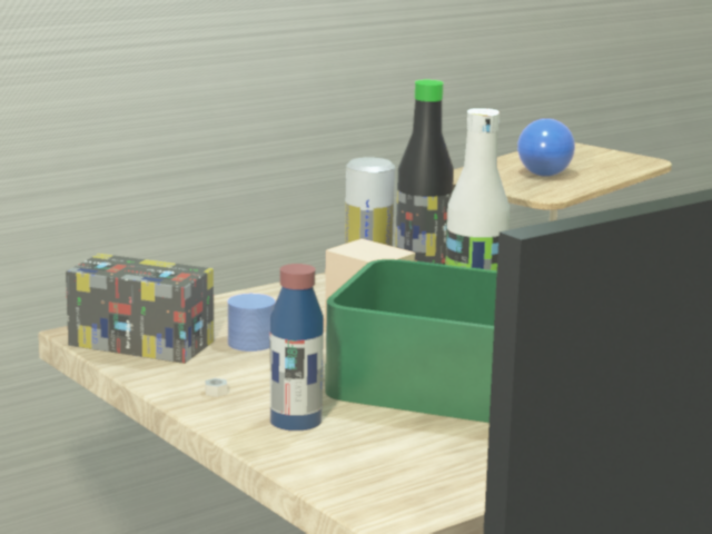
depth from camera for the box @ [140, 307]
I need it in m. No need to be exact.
1.5
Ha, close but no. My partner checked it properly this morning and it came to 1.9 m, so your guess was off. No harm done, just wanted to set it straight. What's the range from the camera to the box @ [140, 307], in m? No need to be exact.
1.9
